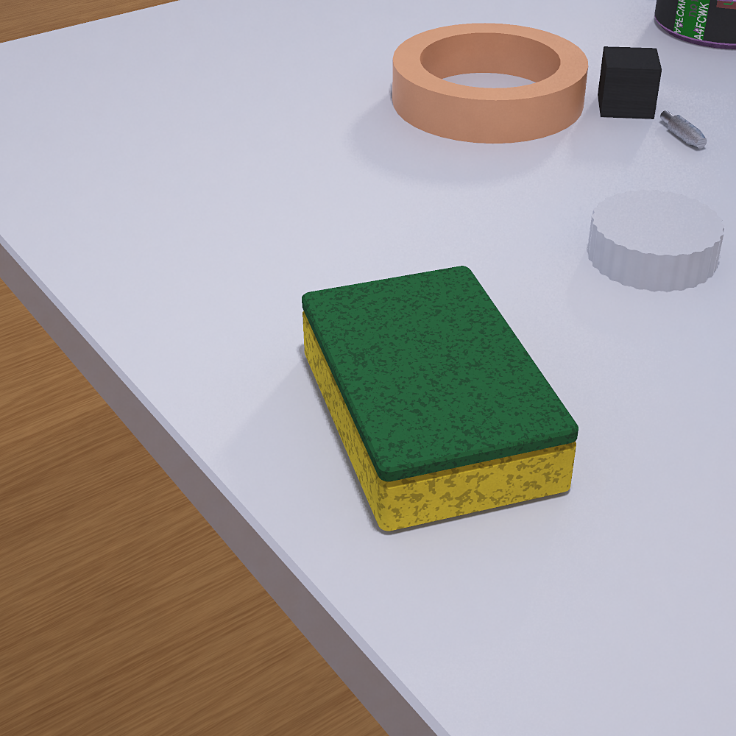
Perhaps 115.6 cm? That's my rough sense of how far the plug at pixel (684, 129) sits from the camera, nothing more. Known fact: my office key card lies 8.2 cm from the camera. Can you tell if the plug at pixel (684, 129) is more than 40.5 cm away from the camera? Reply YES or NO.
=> YES
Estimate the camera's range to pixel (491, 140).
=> 59 cm
